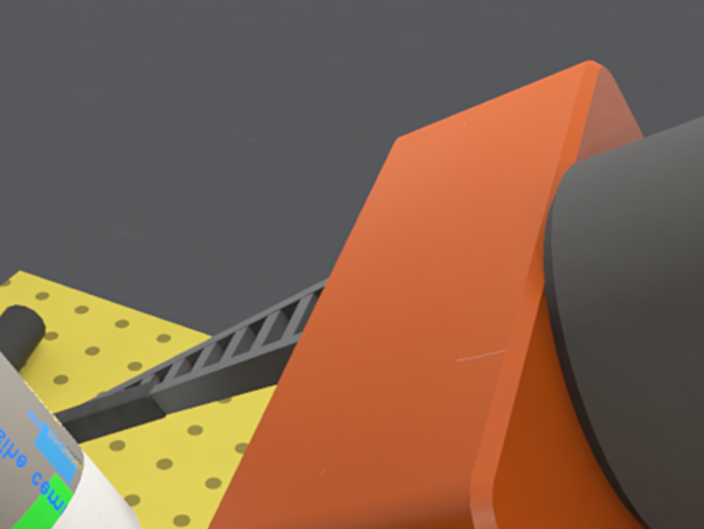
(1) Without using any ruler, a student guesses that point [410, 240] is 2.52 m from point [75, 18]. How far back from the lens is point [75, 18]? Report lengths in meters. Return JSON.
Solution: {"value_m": 2.55}
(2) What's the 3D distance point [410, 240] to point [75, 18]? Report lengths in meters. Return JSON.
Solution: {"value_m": 2.45}
